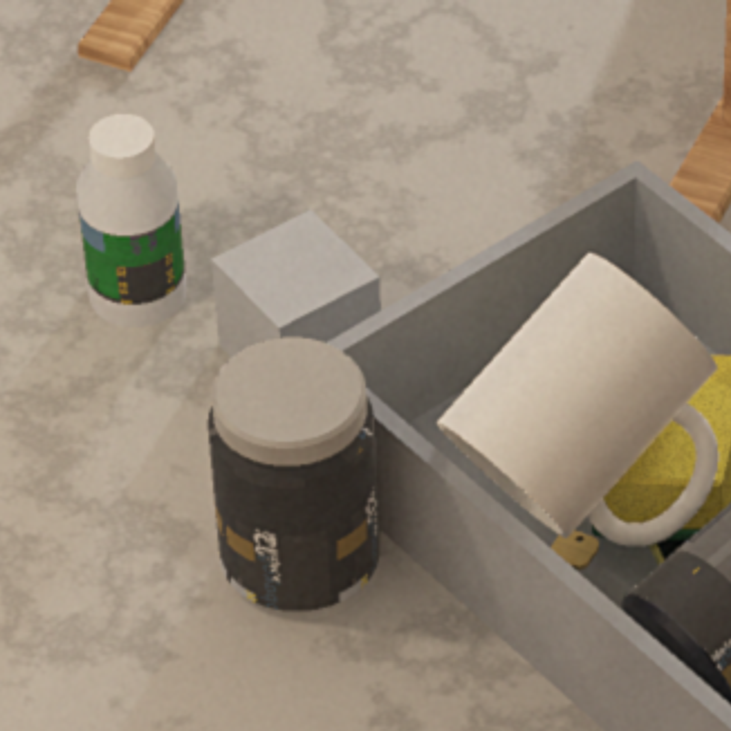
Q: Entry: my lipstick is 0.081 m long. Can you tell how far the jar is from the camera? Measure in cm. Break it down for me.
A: Physical span: about 12.4 cm
Endpoints: (287, 338), (300, 609)
Apparent span = sqrt((300 - 287)^2 + (609 - 338)^2) = 271 px
Focal length: about 4140 px
Depth = focal length * physical span / apparent span = 4140 * 12.4 / 271 = 189.4 cm
